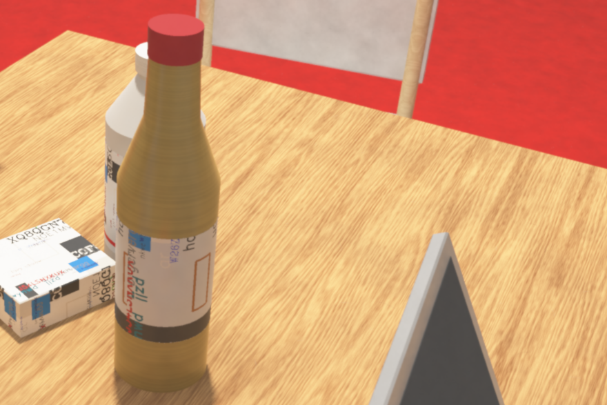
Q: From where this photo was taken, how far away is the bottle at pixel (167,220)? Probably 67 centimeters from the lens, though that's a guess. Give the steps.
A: Physical size ≈ 5.8 cm
Opposite edges: (117, 202), (219, 204)
Size in pixels = √((219 - 117)² + (204 - 202)²) = 102 px
Focal length ≈ 1100 px
Depth = focal length × physical size / size in pixels = 1100 × 5.8 / 102 = 62.5 cm
